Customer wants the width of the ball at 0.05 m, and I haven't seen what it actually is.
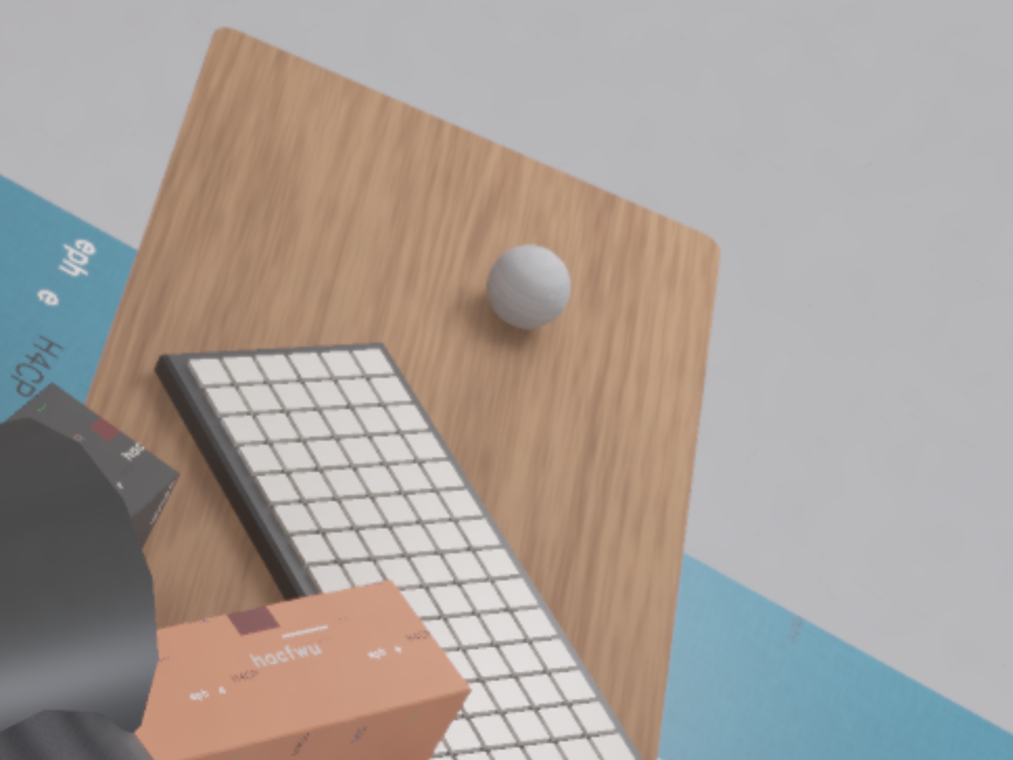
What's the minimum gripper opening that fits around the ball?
0.04 m

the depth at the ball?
1.84 m

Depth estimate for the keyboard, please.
1.63 m

